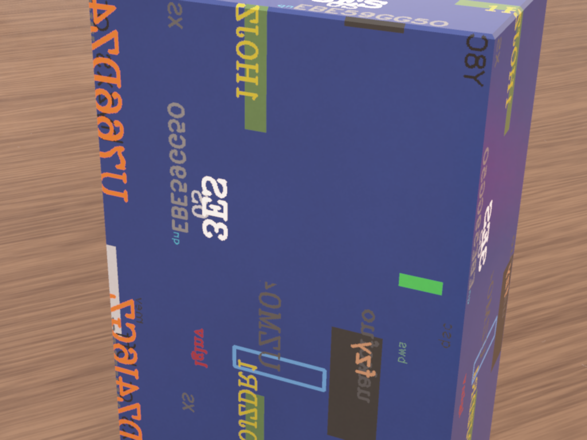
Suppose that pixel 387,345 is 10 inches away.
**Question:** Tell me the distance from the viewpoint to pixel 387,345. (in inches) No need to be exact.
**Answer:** 10 inches

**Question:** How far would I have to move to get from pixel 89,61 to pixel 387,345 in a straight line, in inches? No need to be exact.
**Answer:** 25 inches

